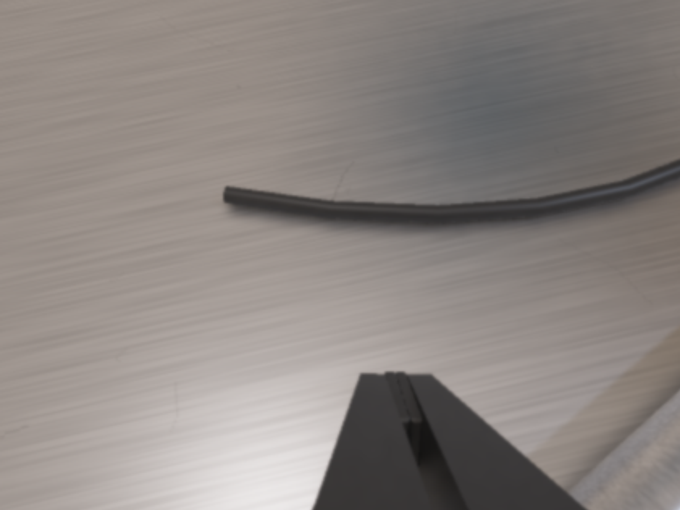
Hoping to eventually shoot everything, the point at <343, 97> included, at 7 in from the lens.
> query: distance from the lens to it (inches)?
6.9 in.
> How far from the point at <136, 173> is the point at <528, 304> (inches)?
4.8 in.
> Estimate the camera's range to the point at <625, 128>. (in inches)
6.4 in.
